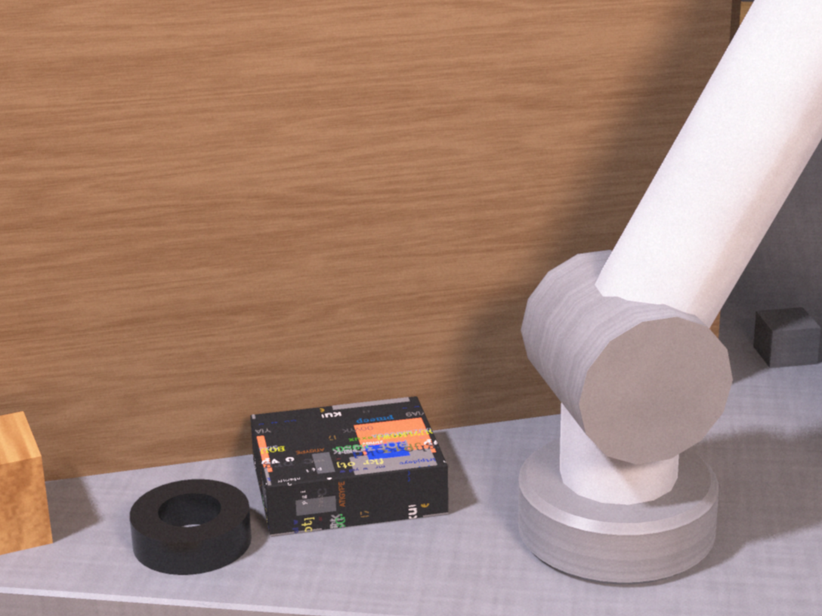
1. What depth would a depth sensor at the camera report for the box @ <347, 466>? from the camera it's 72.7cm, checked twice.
72.7cm
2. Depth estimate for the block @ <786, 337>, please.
86.1cm
